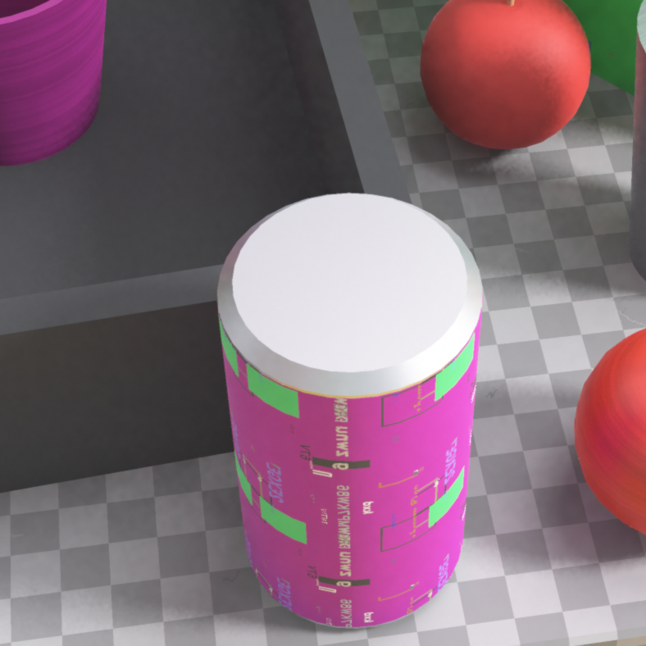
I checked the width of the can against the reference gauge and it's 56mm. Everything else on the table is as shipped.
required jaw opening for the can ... 56mm
